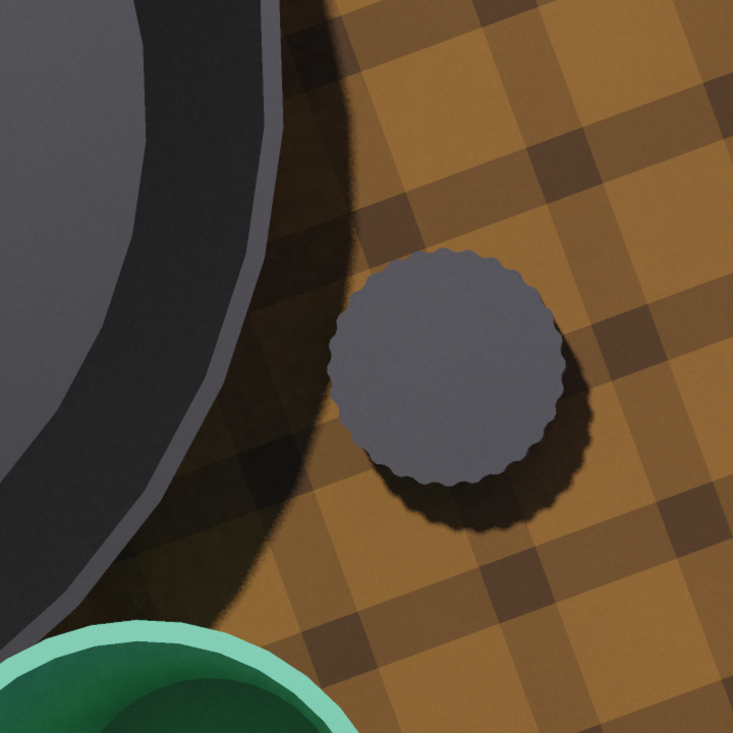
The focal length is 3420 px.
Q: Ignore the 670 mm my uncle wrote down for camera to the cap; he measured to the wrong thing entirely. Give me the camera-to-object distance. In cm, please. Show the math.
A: True size ≈ 3.8 cm
Edges: (338, 408), (554, 326)
Apparent size = sqrt((554 - 338)^2 + (408 - 326)^2) = 231 px
Depth = focal length * true size / apparent size = 3420 * 3.8 / 231 = 56.3 cm
